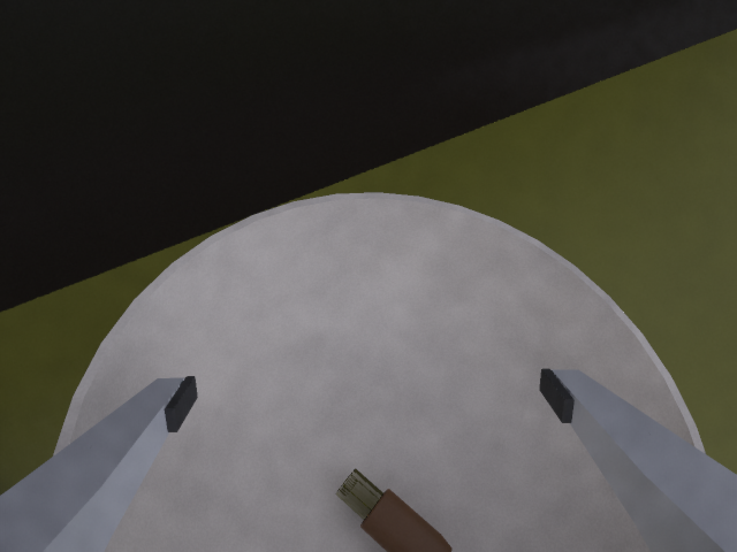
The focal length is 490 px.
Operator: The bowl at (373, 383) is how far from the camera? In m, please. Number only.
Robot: 0.23
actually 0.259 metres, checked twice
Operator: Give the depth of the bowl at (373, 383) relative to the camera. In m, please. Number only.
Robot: 0.259
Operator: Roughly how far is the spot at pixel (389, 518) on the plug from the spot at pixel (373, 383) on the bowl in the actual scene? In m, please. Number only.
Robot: 0.067
